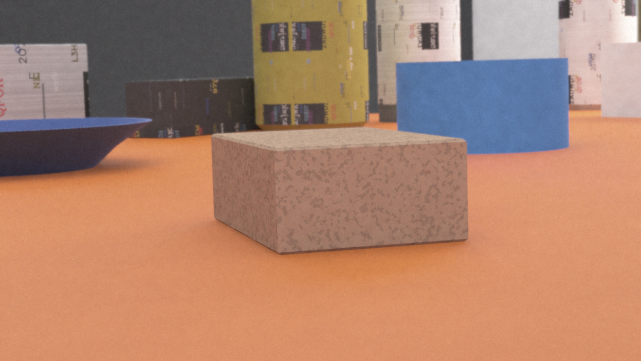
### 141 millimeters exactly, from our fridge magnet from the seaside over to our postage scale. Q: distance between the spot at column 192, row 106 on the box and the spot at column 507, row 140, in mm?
309

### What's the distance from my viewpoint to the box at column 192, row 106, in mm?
862

